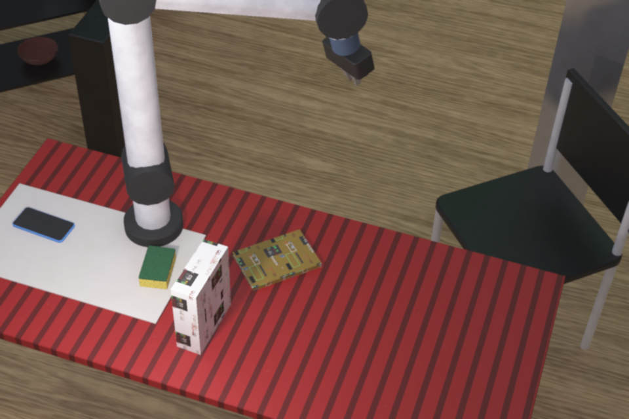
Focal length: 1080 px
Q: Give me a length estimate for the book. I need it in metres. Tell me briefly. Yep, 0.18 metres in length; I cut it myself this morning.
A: From what you told me, 0.18 metres.
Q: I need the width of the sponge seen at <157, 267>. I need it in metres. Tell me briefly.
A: 0.07 metres
